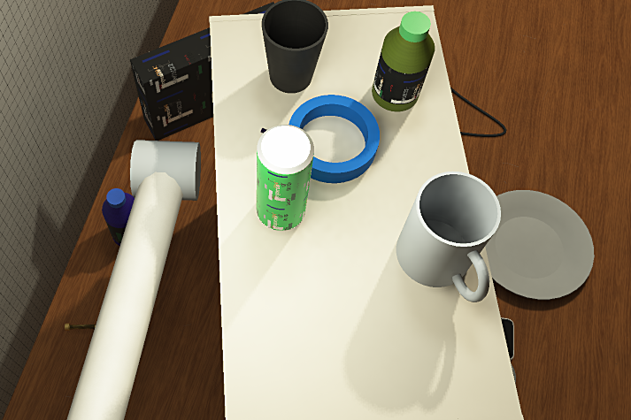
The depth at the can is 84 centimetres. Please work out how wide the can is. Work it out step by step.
Depth = 84.0 cm, as given
Edges: (257, 177), (310, 177)
Span in pixels = 310 − 257 = 53 px
Focal length ≈ 740 px
True span = depth × span in pixels ÷ focal length = 84.0 × 53 ÷ 740 = 6.0 cm
